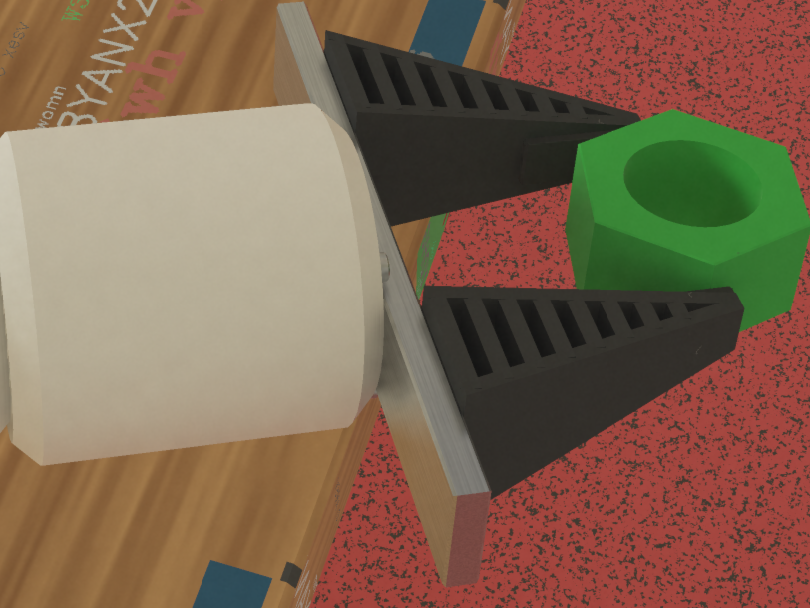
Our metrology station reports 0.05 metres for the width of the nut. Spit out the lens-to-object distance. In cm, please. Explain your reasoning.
Physical size ≈ 5.0 cm (from the question)
Opposite edges: (572, 184), (806, 247)
Apparent size = √((806 - 572)² + (247 - 184)²) = 242 px
Focal length ≈ 2150 px
Depth = focal length × physical size / apparent size = 2150 × 5.0 / 242 = 44.4 cm
